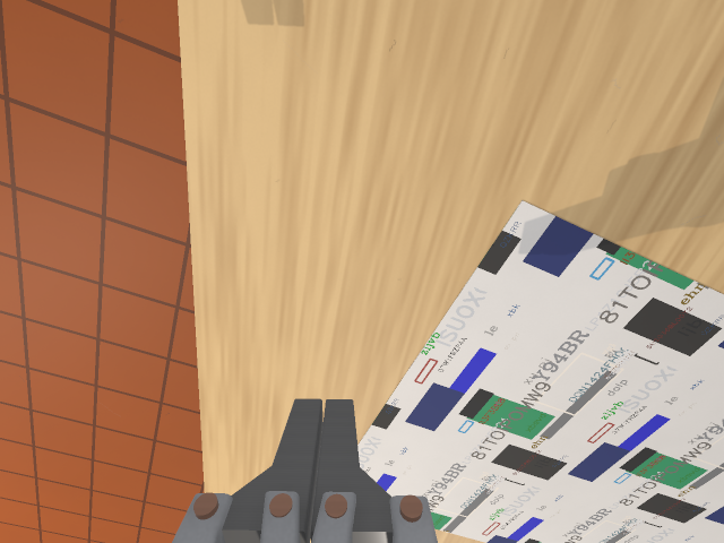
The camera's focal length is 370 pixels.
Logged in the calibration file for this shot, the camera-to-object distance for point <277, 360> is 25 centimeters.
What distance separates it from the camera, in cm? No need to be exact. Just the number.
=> 25
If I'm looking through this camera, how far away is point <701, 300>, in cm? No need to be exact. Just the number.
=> 22
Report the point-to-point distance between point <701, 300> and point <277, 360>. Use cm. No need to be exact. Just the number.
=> 26
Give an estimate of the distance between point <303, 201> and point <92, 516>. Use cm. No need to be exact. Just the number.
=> 38
